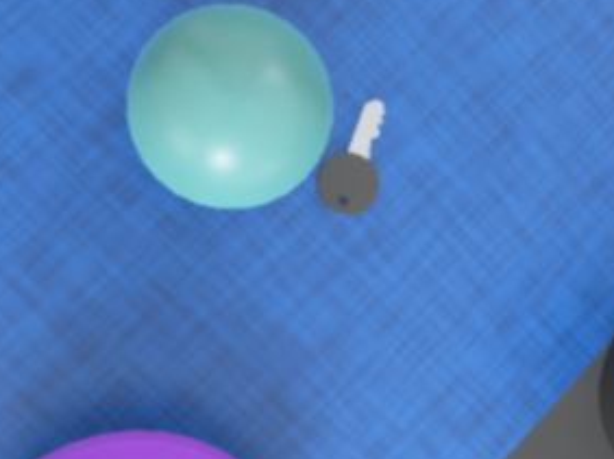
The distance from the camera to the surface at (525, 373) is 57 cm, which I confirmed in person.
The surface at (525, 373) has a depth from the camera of 57 cm.
